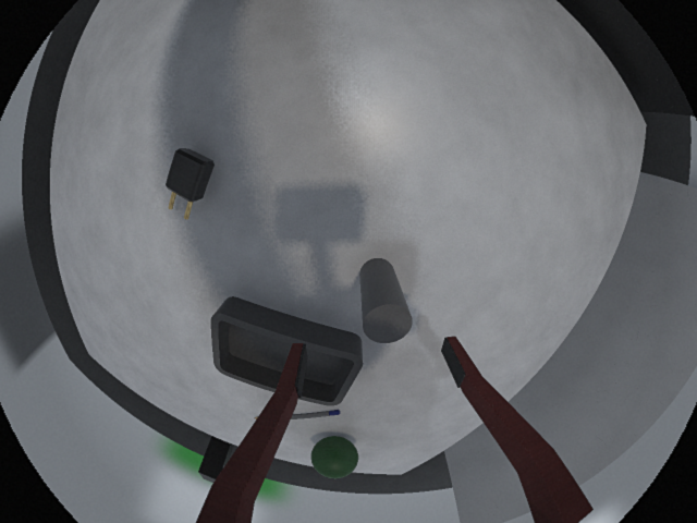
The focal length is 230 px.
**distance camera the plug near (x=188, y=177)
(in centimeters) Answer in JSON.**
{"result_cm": 13}

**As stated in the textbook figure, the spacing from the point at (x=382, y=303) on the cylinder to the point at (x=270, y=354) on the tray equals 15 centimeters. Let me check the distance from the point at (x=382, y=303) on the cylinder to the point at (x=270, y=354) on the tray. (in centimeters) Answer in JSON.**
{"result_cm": 15}

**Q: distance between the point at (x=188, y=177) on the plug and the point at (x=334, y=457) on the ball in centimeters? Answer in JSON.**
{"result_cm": 34}

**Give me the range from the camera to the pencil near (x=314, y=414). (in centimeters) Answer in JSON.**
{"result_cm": 25}

